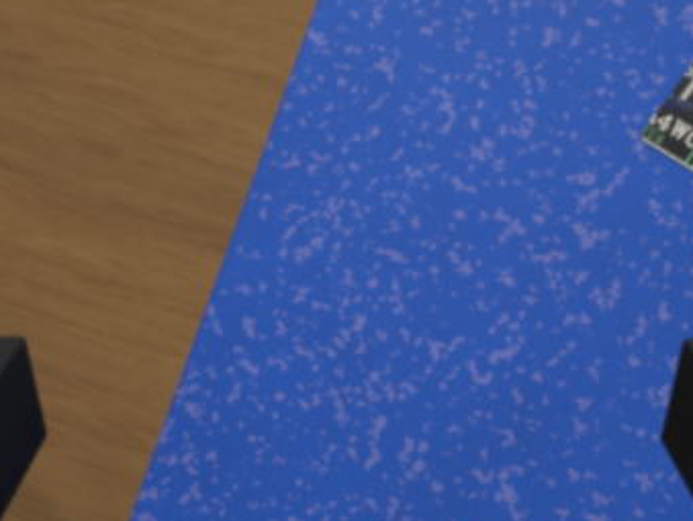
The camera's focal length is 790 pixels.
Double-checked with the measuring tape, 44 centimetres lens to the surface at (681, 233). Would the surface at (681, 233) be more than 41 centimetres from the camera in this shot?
Yes.
